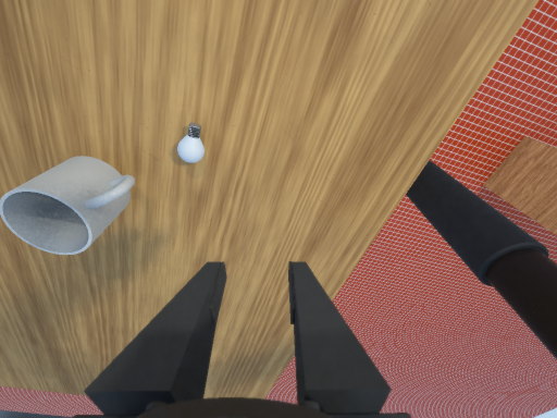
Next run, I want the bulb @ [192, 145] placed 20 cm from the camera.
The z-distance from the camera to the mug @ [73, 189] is 23.6 cm.
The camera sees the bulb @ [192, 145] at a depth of 25 cm.
